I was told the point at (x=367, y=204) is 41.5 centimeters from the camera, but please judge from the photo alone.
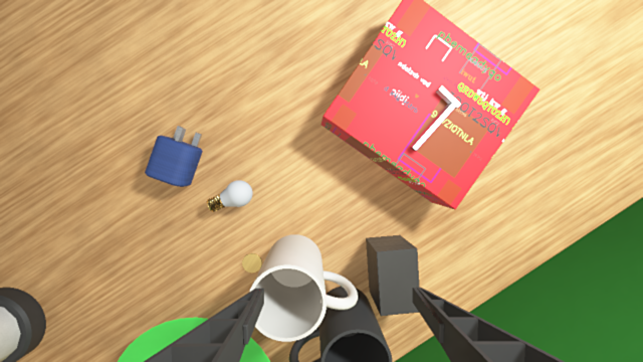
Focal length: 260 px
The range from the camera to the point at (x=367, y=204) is 33.1 centimeters.
